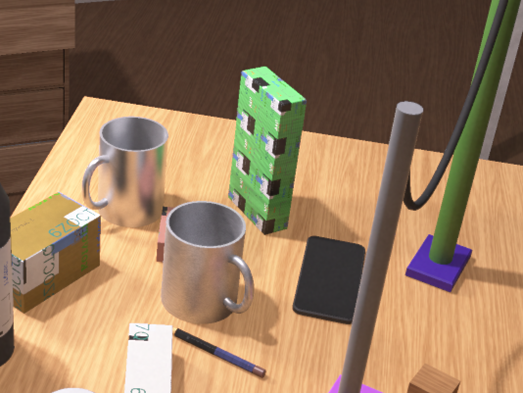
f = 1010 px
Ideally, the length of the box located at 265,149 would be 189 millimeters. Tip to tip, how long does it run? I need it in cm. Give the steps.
Distance from the camera ≈ 125.2 cm
Endpoints: (258, 228), (275, 75)
Size in the image = √((275 − 258)² + (228 − 75)²) = 154 px
Physical size = distance from the camera × size in the image ÷ focal length = 125.2 × 154 ÷ 1010 = 19.1 cm
